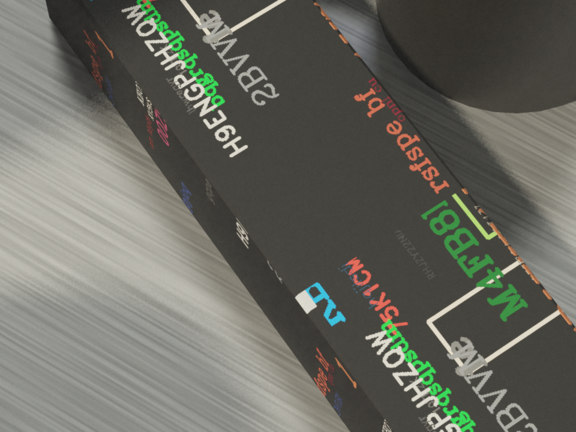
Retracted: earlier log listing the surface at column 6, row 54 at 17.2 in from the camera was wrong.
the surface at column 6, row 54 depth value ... 17.3 in
